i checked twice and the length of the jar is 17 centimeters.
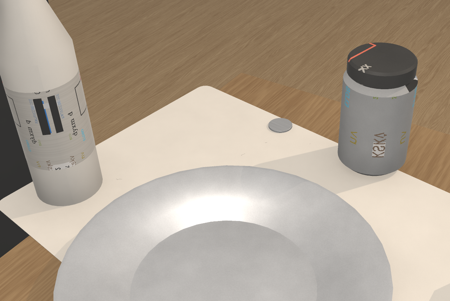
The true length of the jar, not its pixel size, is 17 centimeters.
